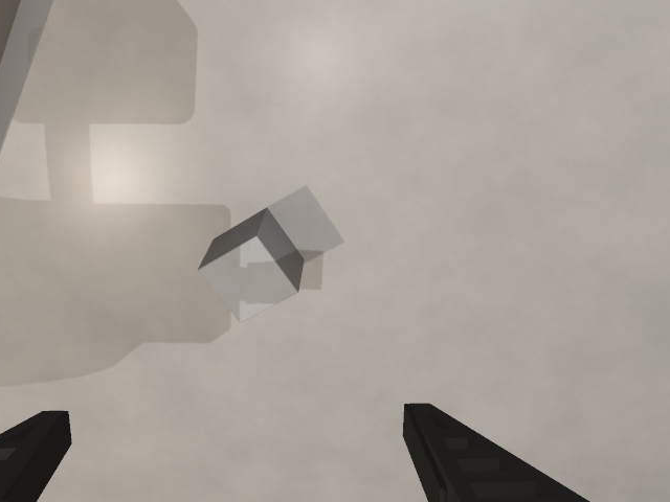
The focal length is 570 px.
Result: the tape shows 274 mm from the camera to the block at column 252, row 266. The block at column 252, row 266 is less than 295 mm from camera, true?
Yes.
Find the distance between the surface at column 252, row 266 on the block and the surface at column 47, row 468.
178 mm
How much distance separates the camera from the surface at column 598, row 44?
259 mm.
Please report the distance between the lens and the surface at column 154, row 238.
That's 309 mm.
